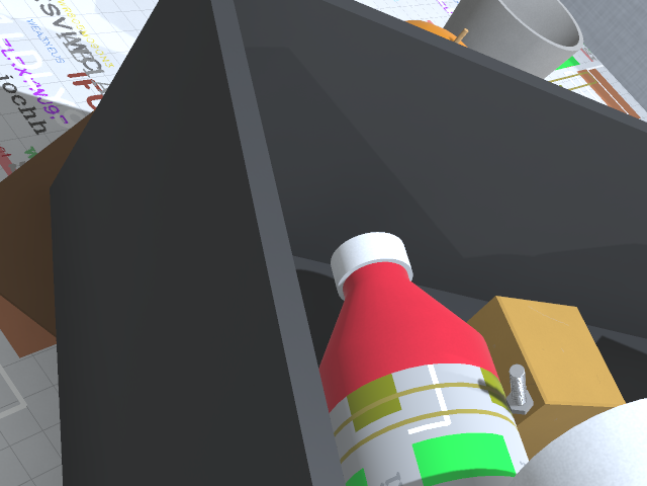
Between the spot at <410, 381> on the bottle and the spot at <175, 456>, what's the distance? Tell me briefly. 4 inches
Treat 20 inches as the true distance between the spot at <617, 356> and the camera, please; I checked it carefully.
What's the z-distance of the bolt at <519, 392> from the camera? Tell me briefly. The depth is 12.6 inches.
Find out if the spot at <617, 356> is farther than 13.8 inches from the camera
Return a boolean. true
